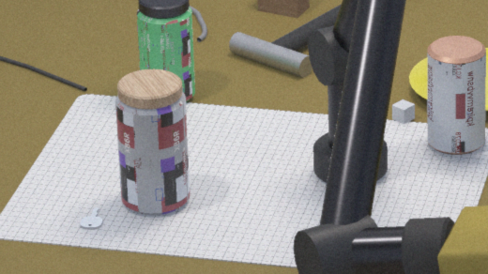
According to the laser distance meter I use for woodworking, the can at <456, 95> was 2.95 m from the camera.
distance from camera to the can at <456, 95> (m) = 2.95
